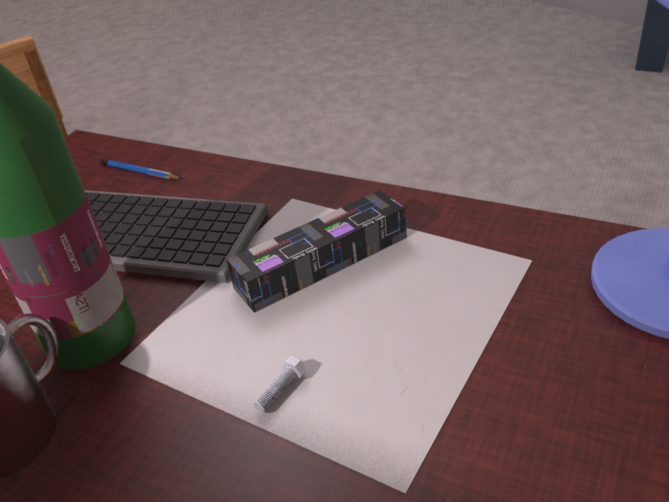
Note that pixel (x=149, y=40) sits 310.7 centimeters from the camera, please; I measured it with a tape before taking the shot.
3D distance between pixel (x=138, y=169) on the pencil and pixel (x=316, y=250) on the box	27.1 centimeters.
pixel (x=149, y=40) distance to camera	310.7 centimeters.
